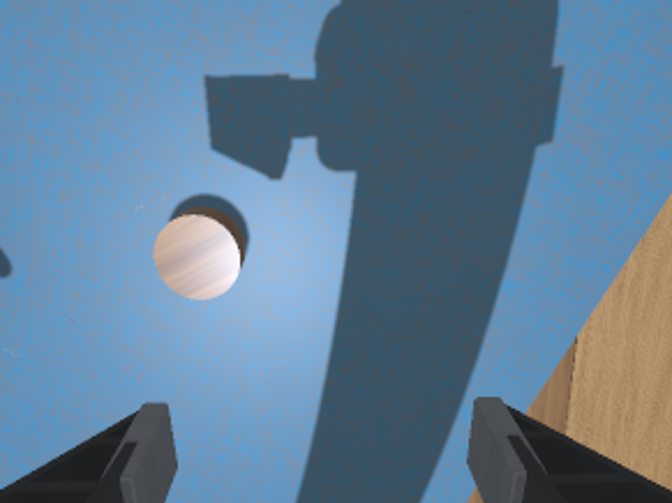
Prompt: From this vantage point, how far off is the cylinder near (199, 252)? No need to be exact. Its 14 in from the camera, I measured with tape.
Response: 14 in

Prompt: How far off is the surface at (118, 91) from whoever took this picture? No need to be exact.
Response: 14 in

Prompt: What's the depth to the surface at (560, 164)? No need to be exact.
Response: 15 in

